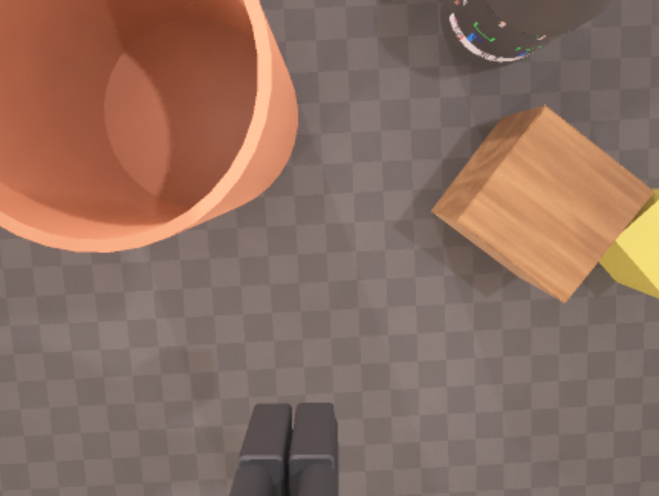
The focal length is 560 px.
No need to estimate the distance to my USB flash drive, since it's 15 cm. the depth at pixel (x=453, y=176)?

23.6 cm

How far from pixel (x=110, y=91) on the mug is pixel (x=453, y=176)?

14.5 cm

